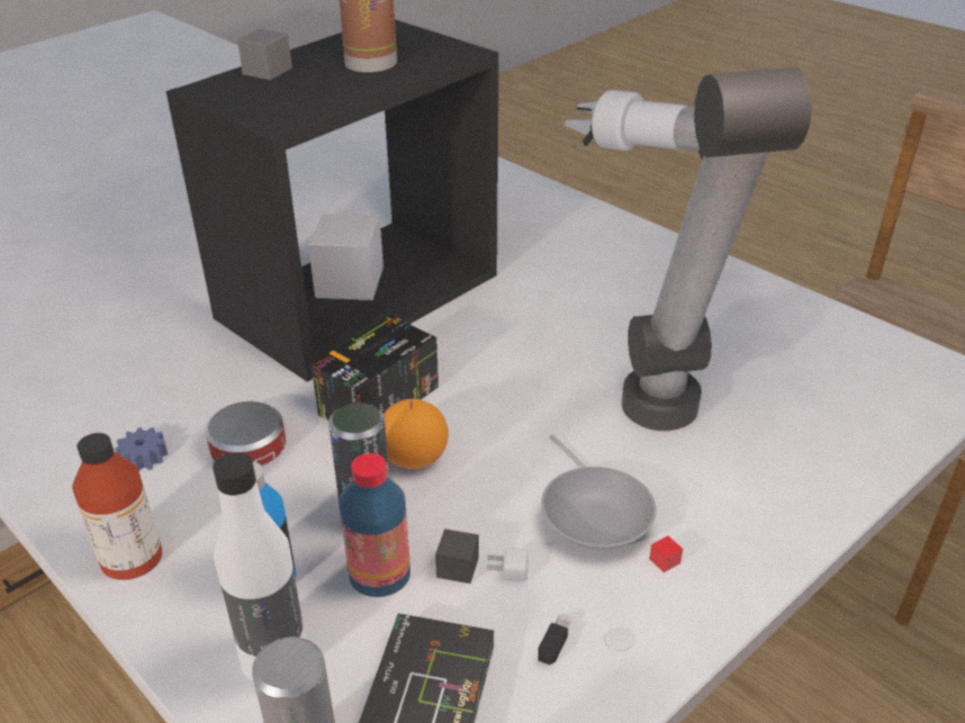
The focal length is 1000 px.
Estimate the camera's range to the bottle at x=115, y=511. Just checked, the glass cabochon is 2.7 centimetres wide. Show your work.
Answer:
Physical size ≈ 5.8 cm
Edge pixels: (82, 516), (145, 495)
Size in the image = sqrt((145 - 82)^2 + (516 - 495)^2) = 66 px
Depth = focal length * physical size / size in the image = 1000 * 5.8 / 66 = 87.9 cm
